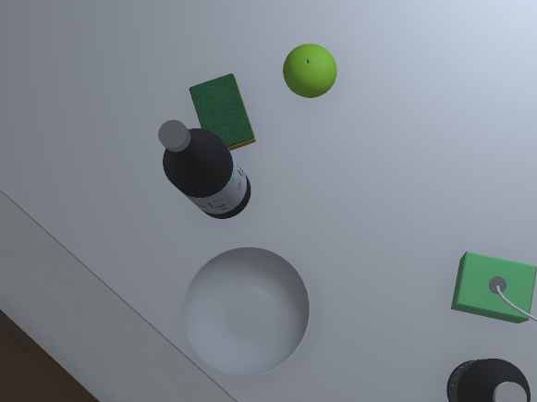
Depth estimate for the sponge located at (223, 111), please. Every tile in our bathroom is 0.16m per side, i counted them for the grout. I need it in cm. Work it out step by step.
Actual size ≈ 10.4 cm
Opposite edges: (210, 80), (233, 149)
Size in the image = sqrt((233 - 210)^2 + (149 - 80)^2) = 73 px
Focal length ≈ 860 px
Distance from the camera = focal length * actual size / size in the image = 860 * 10.4 / 73 = 122.5 cm
